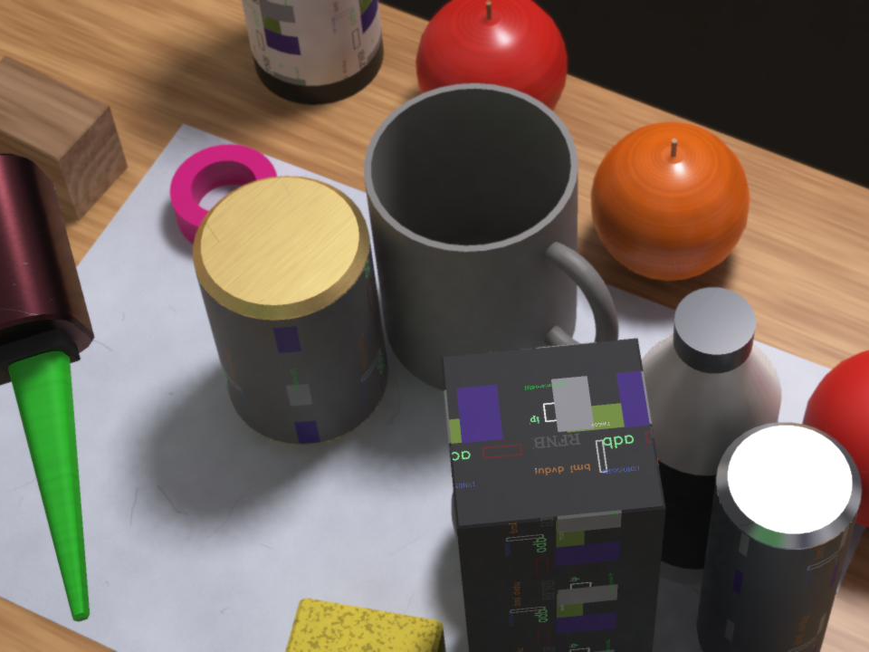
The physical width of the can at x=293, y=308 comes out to 7.1cm.
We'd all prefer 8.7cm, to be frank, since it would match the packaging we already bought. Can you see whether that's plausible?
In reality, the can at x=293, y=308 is 7.1cm wide.
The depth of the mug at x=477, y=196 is 89.8cm.
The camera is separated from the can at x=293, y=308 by 77.8cm.
